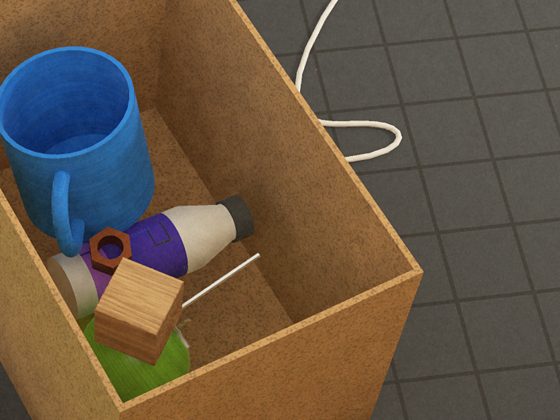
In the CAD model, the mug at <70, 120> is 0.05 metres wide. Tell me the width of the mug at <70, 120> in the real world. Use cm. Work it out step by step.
True span ≈ 5.0 cm, as given
So the width is 5.0 cm.
